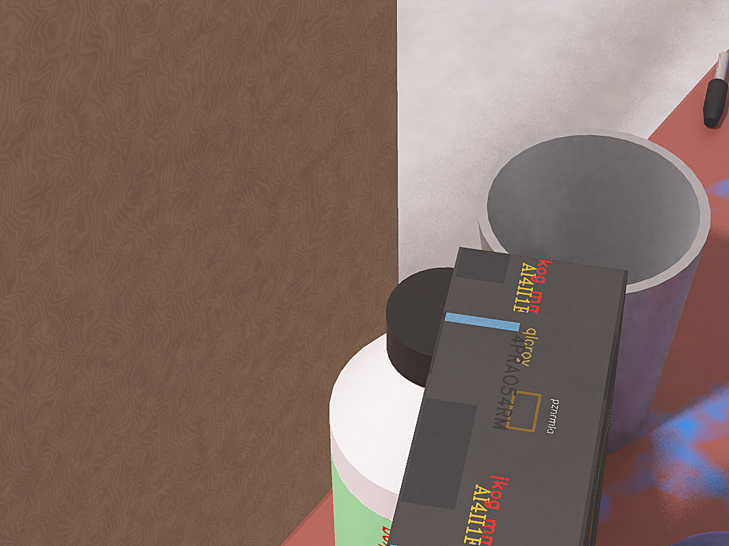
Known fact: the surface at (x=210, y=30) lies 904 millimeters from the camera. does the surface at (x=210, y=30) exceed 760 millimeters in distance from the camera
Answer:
yes
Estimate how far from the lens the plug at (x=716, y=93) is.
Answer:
655 millimeters
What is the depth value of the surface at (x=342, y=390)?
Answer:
474 millimeters
